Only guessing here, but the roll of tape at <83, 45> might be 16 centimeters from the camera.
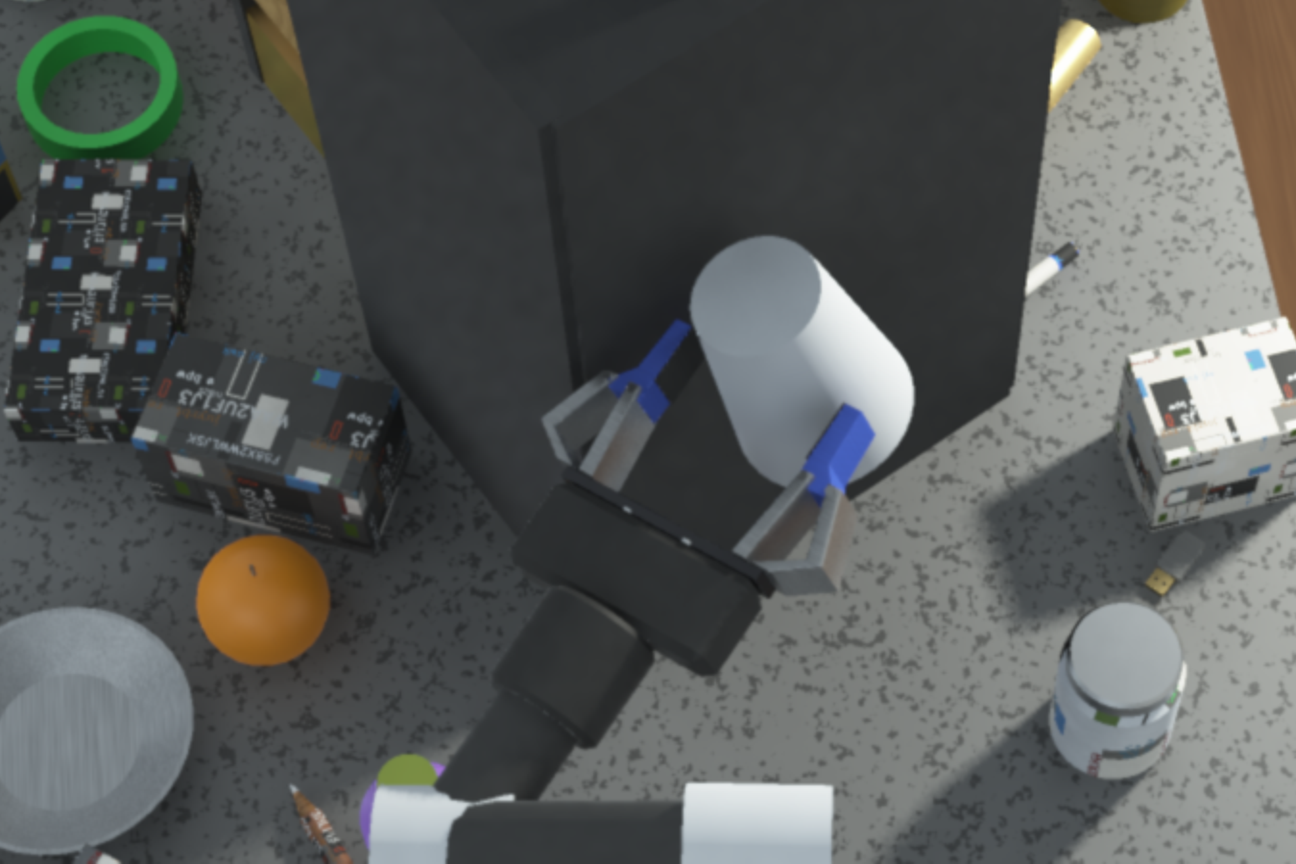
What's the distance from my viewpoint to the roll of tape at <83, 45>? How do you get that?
Physical size ≈ 9.7 cm
Endpoints: (18, 87), (181, 87)
Size in pixels = 181 − 18 = 163 px
Focal length ≈ 3140 px
Depth = focal length × physical size ÷ size in pixels = 3140 × 9.7 ÷ 163 = 186.9 cm
